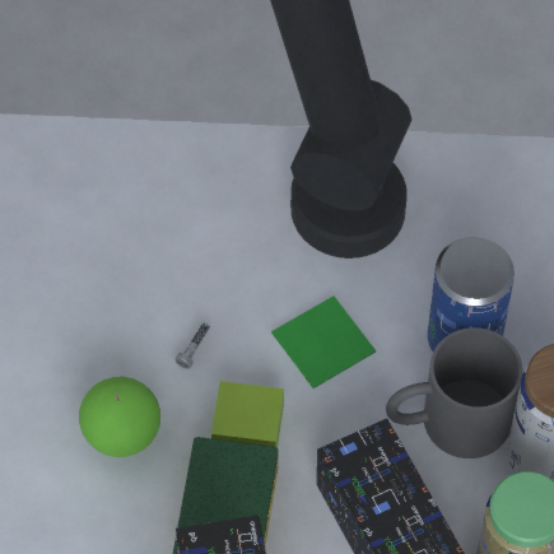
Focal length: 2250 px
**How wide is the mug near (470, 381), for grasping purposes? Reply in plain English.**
Maybe 0.08 meters.

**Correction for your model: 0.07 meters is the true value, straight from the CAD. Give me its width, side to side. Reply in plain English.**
You said it's 0.07 meters.

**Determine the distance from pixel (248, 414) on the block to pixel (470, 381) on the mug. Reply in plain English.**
0.17 meters

